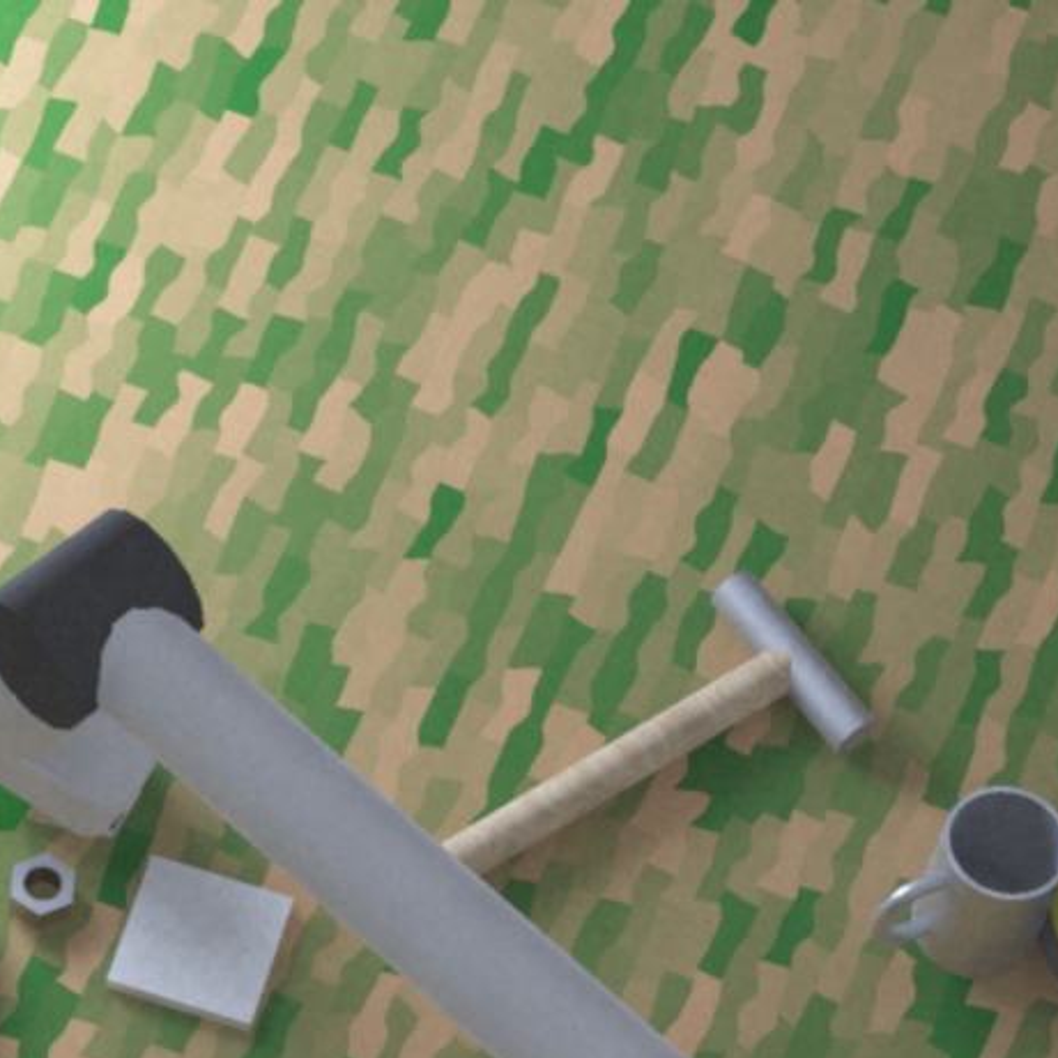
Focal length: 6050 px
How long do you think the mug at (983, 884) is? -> 10 cm
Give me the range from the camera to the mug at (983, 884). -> 317 cm
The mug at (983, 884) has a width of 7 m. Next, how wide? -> I think there's been a mix-up: it looks like 7 cm, not 7 m.
